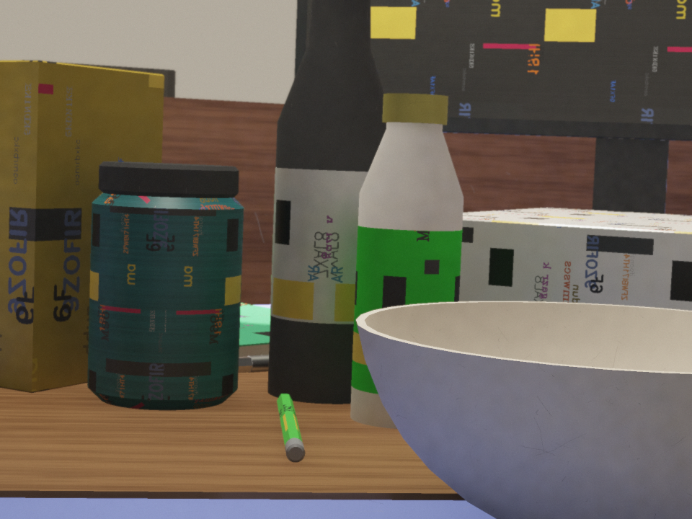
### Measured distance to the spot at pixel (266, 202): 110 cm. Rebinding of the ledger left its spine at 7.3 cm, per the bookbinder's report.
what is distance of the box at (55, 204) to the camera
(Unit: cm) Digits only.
56.9

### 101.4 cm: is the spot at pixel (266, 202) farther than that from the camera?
yep

